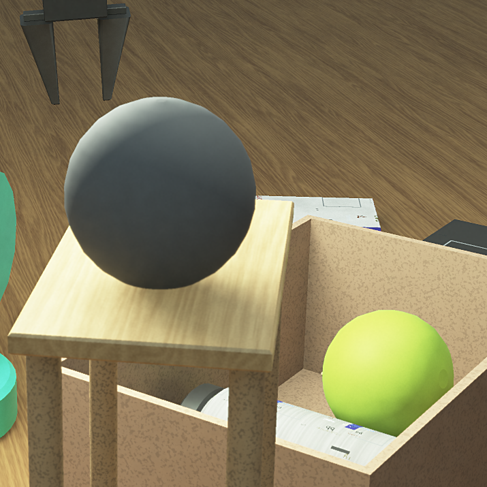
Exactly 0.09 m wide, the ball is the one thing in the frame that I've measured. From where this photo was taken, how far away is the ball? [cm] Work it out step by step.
Actual span ≈ 9.0 cm (from the question)
Edges: (92, 126), (228, 261)
Span in the image = √((228 - 92)² + (261 - 126)²) = 192 px
Focal length ≈ 1430 px
Distance from the camera = focal length × actual span / span in the image = 1430 × 9.0 / 192 = 67.0 cm
